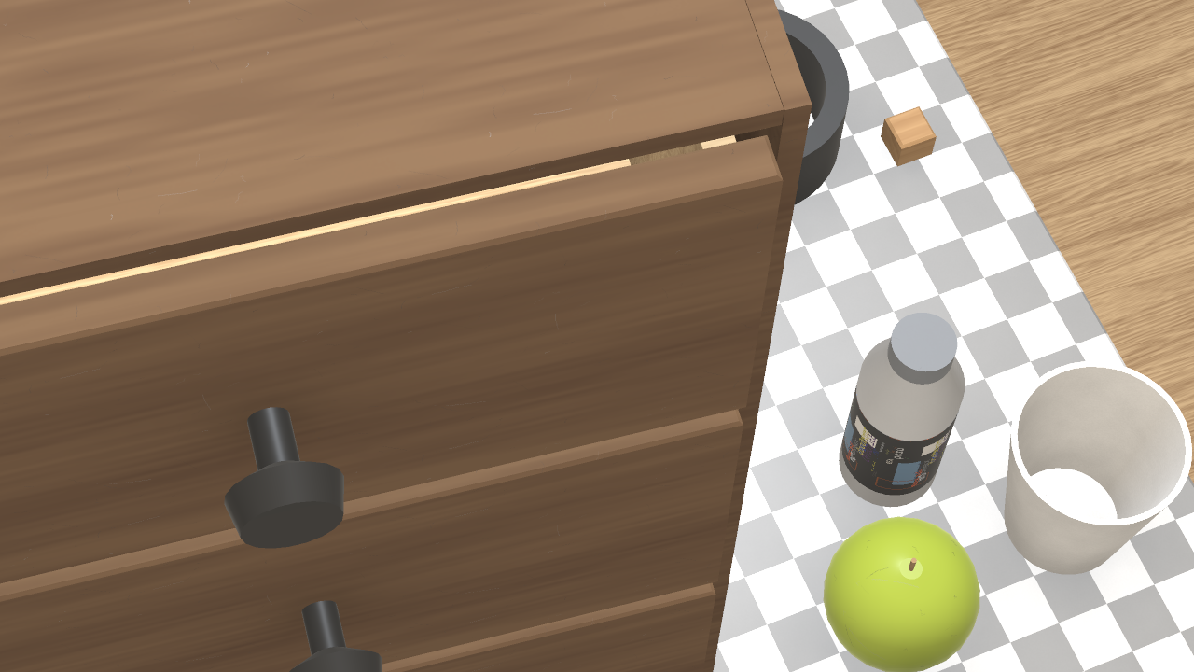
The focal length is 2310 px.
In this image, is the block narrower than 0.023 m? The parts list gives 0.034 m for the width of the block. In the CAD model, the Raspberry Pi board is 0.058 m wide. No
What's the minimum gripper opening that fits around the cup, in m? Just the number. 0.139
